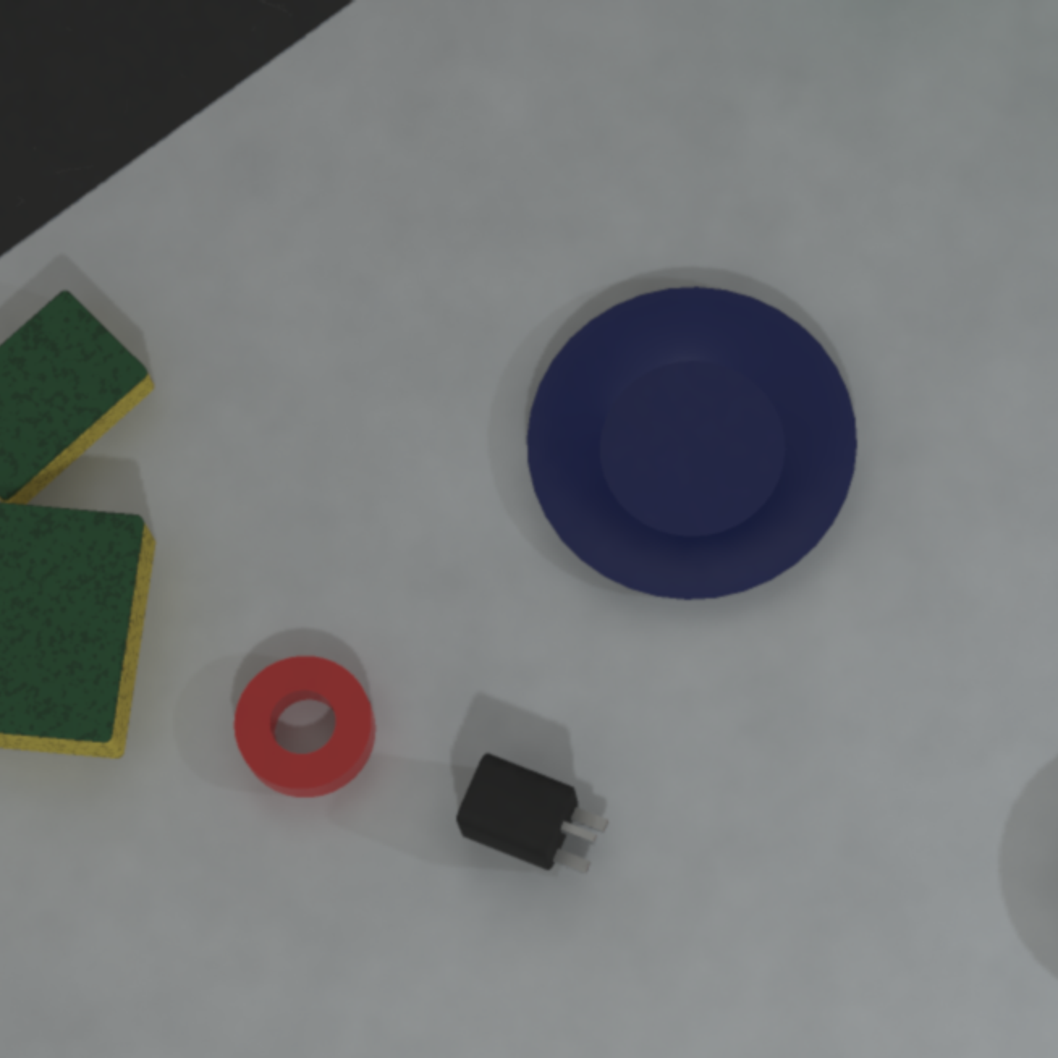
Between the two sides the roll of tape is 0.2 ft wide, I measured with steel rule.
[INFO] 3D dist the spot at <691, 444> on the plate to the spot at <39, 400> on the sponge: 1 ft
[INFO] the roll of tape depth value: 5.1 ft
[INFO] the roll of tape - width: 0.2 ft
